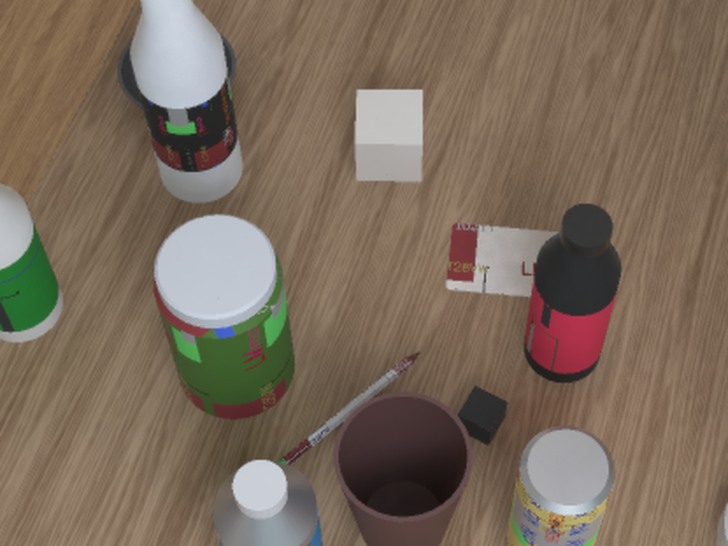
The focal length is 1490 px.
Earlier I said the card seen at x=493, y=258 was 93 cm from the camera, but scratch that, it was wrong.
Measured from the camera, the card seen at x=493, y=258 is 104 cm away.
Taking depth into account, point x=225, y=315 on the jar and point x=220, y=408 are 12 cm apart.
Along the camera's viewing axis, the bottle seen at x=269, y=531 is 84 cm out.
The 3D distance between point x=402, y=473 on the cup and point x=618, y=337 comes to 18 cm.
